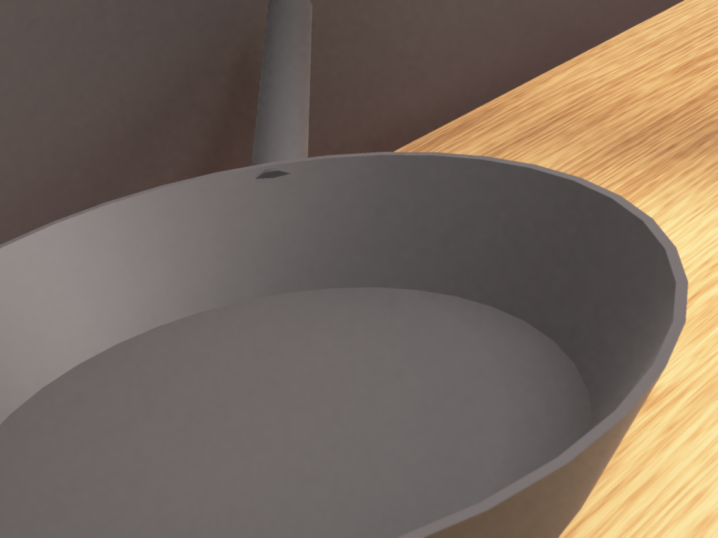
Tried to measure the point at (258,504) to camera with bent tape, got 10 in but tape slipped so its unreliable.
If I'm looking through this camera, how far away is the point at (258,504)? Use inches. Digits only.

12

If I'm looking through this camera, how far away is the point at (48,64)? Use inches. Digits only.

21

